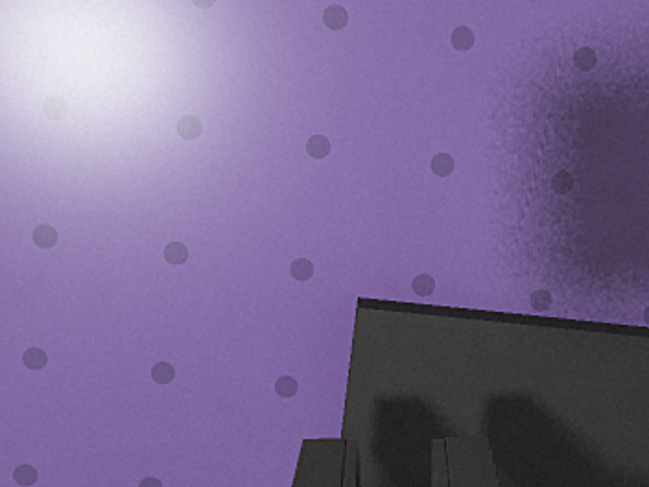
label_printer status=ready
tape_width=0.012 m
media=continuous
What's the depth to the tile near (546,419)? ~0.157 m.
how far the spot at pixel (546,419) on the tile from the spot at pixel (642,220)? ~0.048 m.
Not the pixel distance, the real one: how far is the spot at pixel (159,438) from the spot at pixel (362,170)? ~0.072 m.
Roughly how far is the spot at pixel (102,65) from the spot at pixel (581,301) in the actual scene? ~0.111 m.
